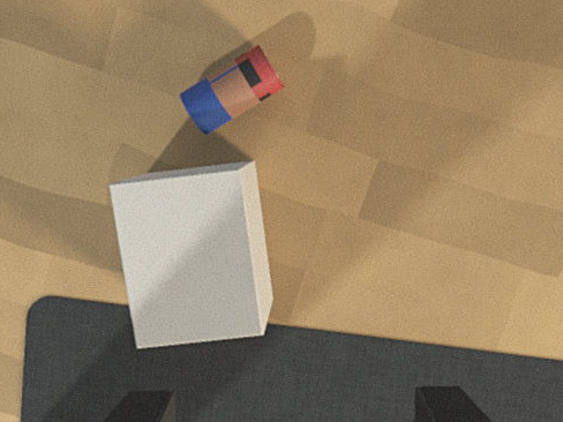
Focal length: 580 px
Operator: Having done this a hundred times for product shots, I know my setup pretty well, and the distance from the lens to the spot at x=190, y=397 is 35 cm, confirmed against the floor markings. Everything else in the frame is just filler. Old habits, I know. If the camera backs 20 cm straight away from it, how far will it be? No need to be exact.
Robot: 55 cm
